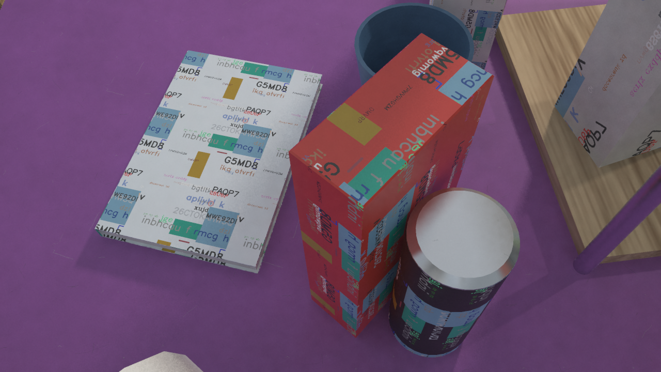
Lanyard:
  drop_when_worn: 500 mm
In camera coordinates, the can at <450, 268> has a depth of 249 mm.
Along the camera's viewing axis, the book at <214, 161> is 426 mm out.
